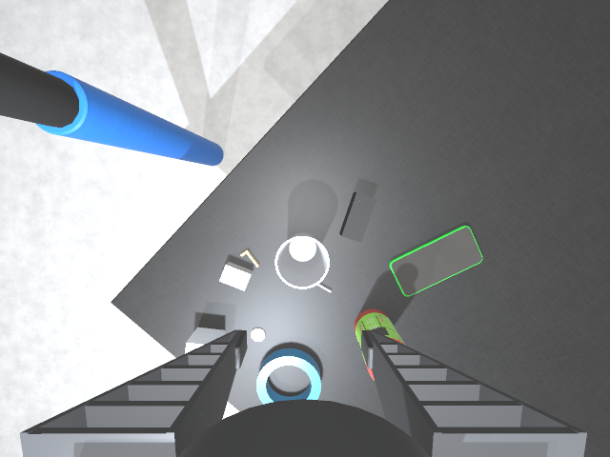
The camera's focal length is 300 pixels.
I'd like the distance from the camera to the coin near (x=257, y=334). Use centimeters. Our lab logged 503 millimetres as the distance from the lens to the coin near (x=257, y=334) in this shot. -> It's 50.3 cm away.
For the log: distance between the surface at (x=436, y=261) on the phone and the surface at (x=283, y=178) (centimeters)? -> Straight line: 27.9 cm.
